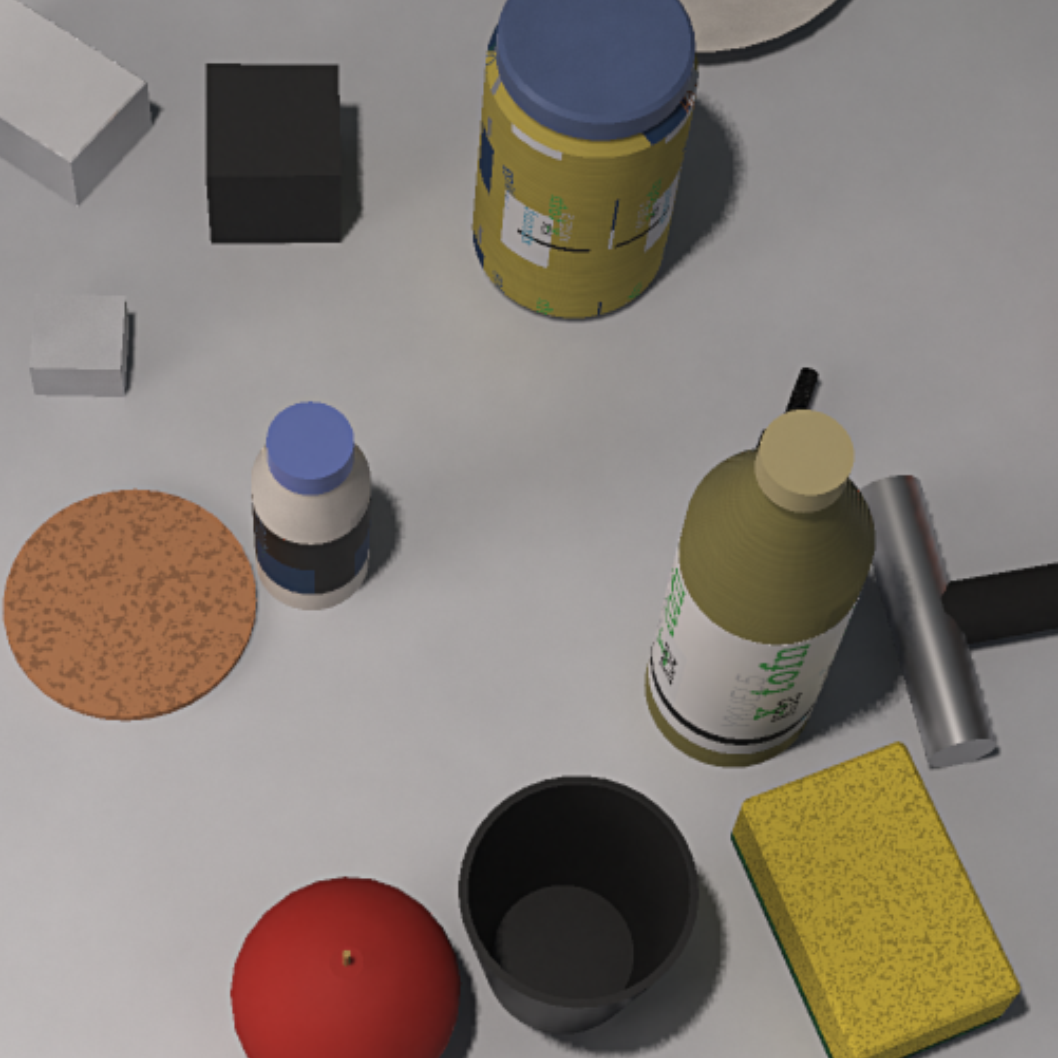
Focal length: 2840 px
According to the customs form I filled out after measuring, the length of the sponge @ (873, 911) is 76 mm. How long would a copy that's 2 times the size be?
152 mm.
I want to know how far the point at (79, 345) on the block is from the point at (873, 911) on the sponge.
266 mm.
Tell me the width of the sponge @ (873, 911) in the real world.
51 mm.
